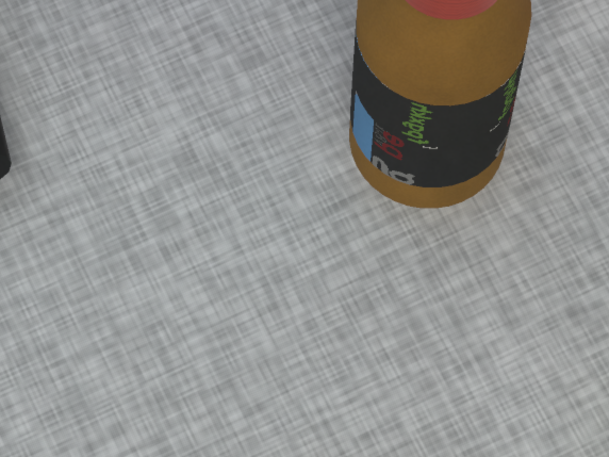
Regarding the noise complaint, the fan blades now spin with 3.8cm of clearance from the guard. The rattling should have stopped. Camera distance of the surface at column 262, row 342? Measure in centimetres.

~66.4 centimetres

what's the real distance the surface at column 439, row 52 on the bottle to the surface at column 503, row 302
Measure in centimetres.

~9.8 centimetres

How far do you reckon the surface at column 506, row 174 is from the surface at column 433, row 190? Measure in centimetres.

~2.8 centimetres

